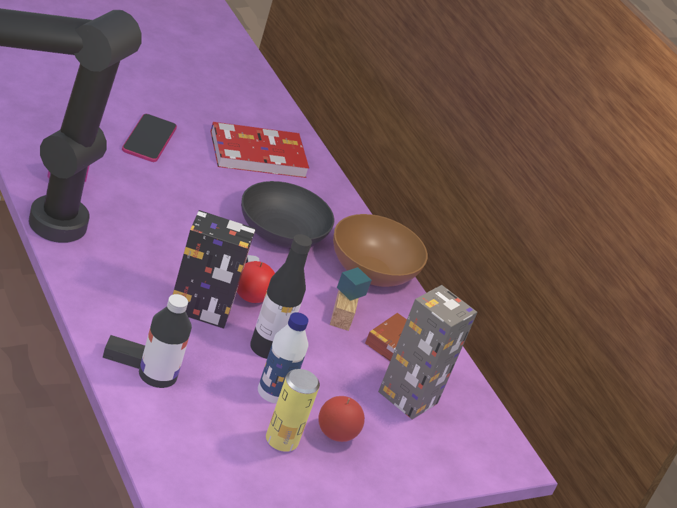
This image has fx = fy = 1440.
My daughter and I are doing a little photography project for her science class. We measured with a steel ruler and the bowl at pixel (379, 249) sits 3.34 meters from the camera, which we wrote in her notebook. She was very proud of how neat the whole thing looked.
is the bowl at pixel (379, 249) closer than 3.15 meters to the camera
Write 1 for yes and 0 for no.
0
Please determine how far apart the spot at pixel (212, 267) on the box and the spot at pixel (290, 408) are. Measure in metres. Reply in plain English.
From the spot at pixel (212, 267) on the box to the spot at pixel (290, 408) it is 0.38 meters.
